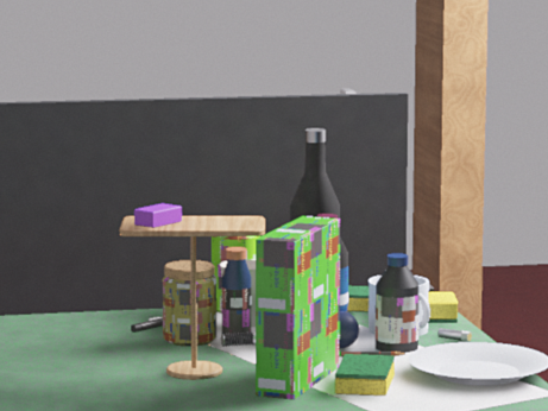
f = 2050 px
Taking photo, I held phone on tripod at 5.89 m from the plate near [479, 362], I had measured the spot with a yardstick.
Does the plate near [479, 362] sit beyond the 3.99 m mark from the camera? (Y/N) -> Y.
